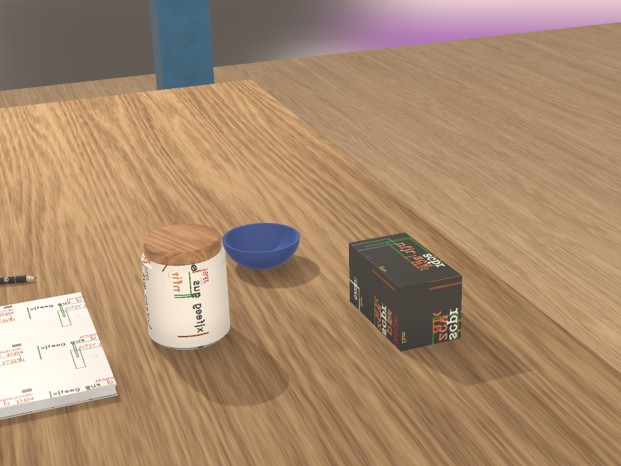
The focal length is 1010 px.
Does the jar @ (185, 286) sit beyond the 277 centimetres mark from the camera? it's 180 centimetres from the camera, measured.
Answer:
no
